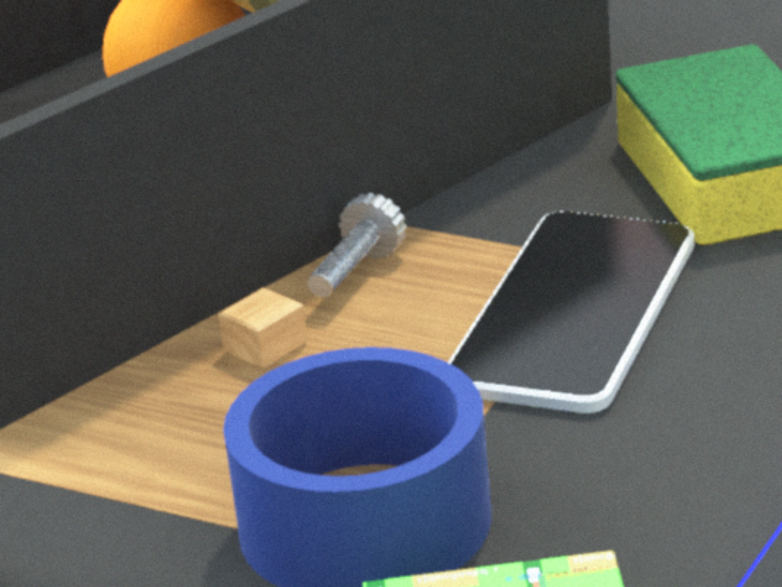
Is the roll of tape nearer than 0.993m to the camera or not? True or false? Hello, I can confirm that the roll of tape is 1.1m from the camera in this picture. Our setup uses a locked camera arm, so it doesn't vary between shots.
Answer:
False.
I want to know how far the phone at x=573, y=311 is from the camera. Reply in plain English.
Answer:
The depth is 1.201m.
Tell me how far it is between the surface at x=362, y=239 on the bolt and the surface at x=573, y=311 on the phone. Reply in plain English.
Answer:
0.124m
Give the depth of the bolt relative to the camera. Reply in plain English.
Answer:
Depth: 1.246m.
